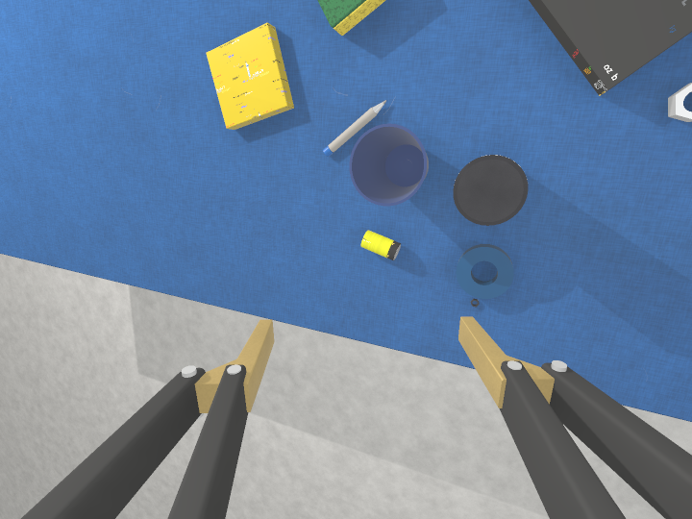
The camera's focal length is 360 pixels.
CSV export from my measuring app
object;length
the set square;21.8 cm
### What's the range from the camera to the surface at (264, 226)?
Depth: 57.9 cm.

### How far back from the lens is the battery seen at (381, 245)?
Depth: 48.9 cm.

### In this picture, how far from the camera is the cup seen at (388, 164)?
48.1 cm or so.

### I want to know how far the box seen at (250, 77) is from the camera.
Estimated at 50.5 cm.

